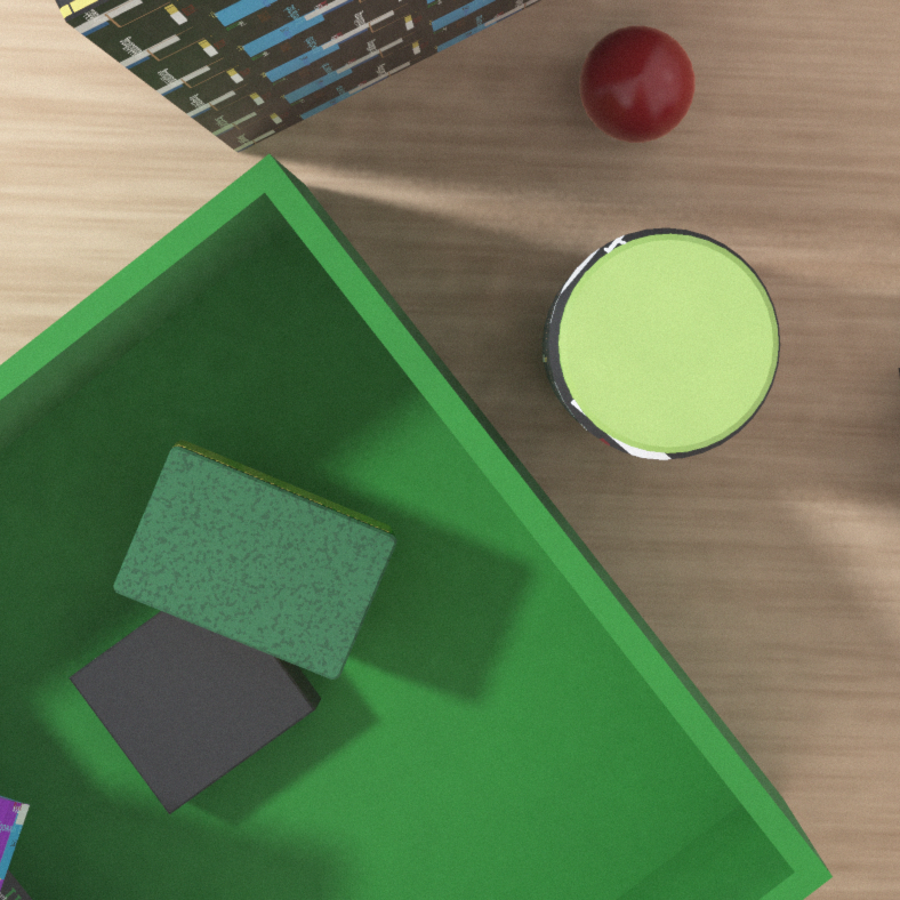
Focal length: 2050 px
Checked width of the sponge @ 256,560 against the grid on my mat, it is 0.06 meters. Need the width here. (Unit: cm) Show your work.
Physical size ≈ 6.0 cm (your figure)
No estimate is needed, so the answer is 6.0 cm.
